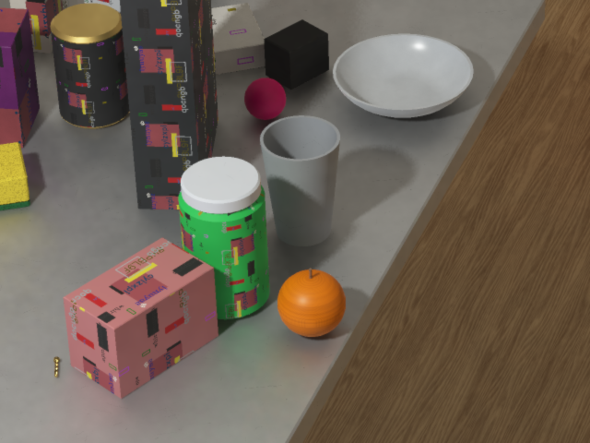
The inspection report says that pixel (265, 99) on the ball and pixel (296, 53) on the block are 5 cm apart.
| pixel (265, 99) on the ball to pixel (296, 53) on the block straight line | 5 cm. |
